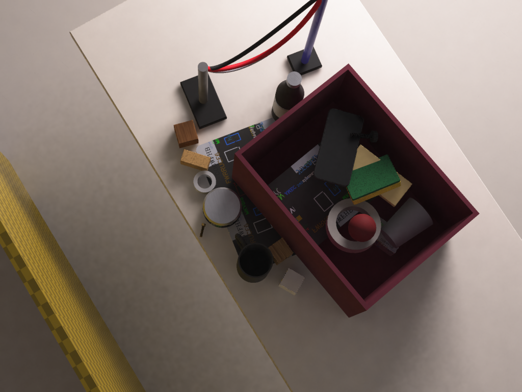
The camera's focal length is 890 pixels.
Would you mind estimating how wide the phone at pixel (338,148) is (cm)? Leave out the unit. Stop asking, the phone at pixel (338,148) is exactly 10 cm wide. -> 10
